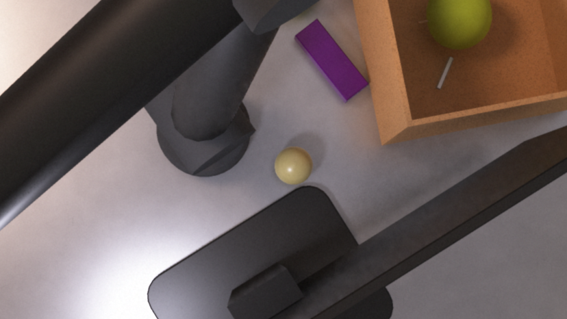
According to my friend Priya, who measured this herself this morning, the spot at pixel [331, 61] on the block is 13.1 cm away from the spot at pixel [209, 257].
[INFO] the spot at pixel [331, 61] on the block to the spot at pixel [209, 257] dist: 13.1 cm.
